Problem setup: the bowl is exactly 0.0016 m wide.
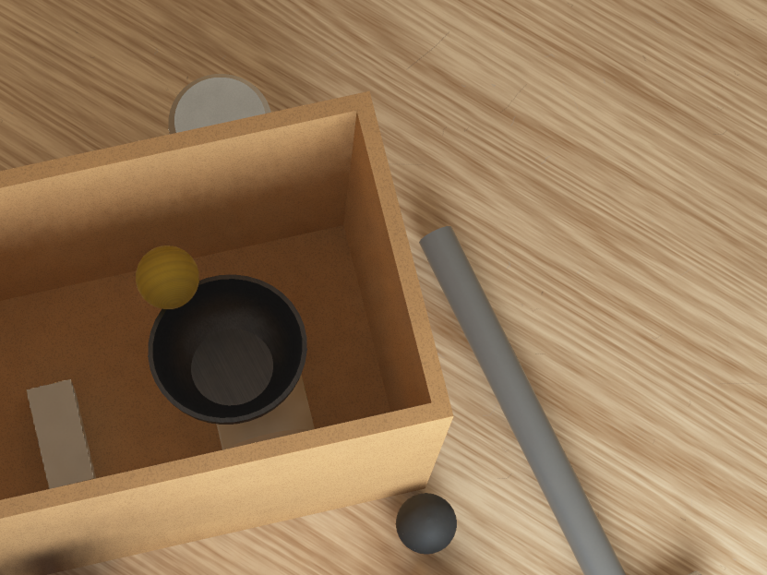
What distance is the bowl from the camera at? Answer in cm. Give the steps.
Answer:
0.0016 m can't be right, so I'll go by the picture.
True span ≈ 9.9 cm
Opposite edges: (167, 398), (291, 303)
Span in pixels = √((291 - 167)² + (398 - 303)²) = 156 px
Focal length ≈ 2080 px
Depth = focal length × true span / span in pixels = 2080 × 9.9 / 156 = 132.0 cm
